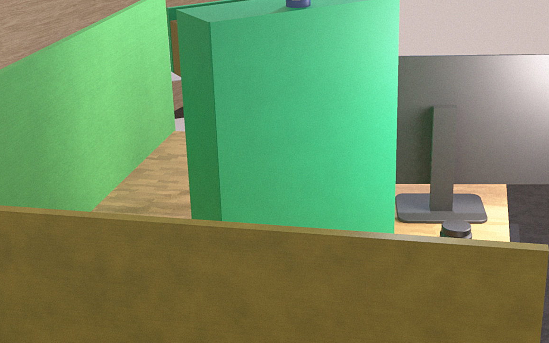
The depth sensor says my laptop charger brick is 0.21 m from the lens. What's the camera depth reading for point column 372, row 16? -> 1.7 m
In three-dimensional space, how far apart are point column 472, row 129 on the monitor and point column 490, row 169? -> 0.11 m
